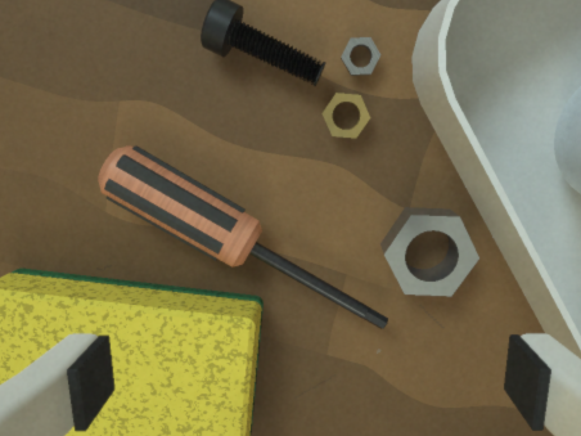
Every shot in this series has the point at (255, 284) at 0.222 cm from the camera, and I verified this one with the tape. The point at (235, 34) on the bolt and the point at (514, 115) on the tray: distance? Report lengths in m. ~0.11 meters.
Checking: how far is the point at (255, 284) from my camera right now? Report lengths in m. I think there's been a mix-up: it looks like 0.222 meters, not 0.222 cm.
